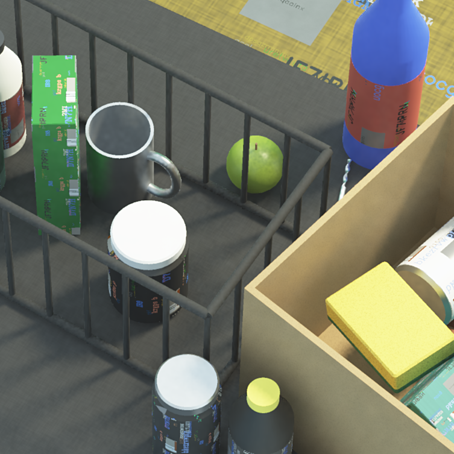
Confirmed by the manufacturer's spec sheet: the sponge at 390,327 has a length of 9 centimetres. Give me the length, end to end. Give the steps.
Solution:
True size ≈ 9.0 cm (as stated)
No estimate is needed, so the answer is 9.0 cm.
